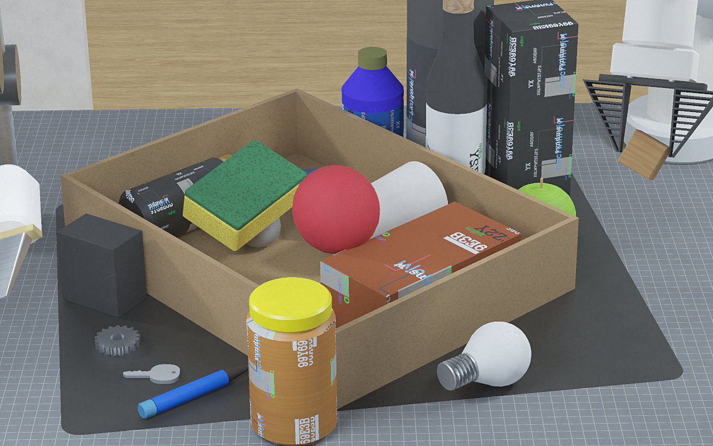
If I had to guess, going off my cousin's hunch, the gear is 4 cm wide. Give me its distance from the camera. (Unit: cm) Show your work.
Physical size ≈ 4.0 cm
Edge pixels: (94, 342), (139, 339)
Size in pixels = √((139 − 94)² + (342 − 339)²) = 45 px
Focal length ≈ 1880 px
Depth = focal length × physical size ÷ size in pixels = 1880 × 4.0 ÷ 45 = 167.1 cm
